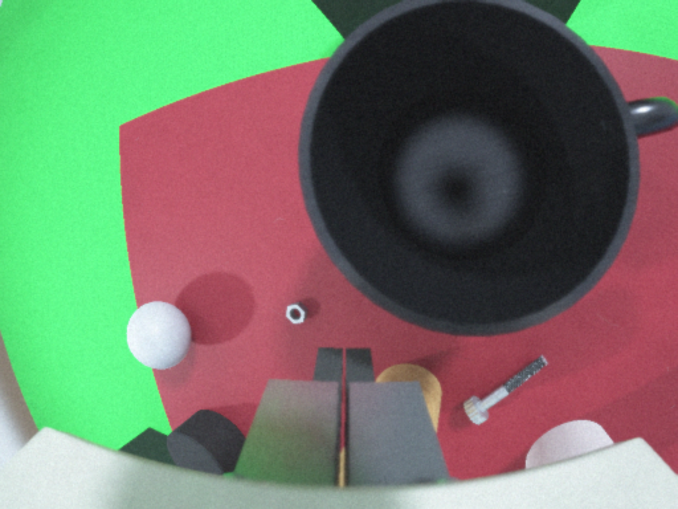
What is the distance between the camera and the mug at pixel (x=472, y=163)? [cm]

12.8 centimeters.

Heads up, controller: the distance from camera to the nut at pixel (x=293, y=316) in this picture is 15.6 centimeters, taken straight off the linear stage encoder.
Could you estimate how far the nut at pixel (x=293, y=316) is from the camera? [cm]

15.6 centimeters.

